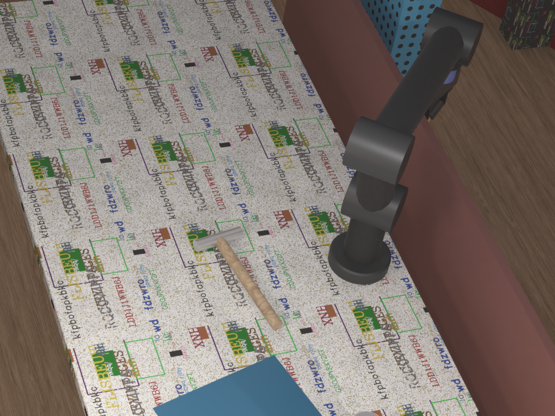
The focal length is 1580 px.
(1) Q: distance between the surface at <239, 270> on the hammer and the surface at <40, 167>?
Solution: Around 52 cm, point to point.
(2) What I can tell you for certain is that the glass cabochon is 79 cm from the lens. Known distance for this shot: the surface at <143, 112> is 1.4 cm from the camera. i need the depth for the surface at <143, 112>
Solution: I think there's been a mix-up: it looks like 368 cm, not 1.4 cm.
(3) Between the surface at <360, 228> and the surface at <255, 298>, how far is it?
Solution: The distance is about 26 cm.
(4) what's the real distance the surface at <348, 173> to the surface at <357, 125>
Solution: The distance is about 60 cm.
